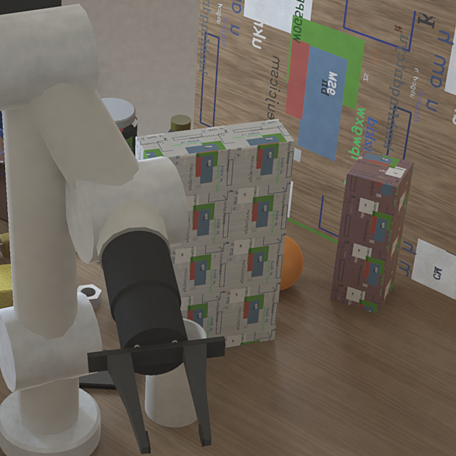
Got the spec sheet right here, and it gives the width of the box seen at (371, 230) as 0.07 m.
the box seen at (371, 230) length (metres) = 0.18
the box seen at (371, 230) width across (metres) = 0.07
